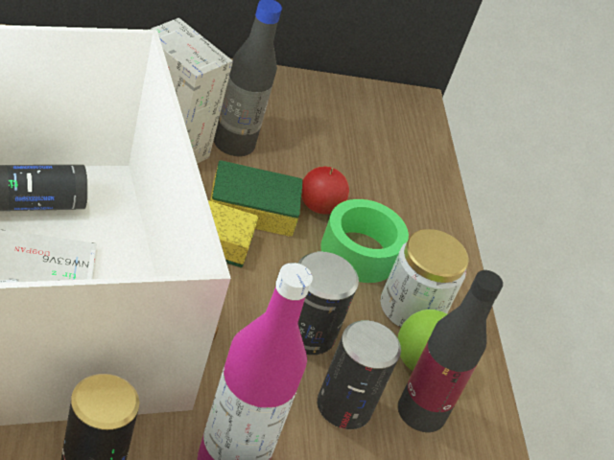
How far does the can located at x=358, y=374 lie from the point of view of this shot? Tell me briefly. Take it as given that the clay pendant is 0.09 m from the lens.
1.27 m from the camera.
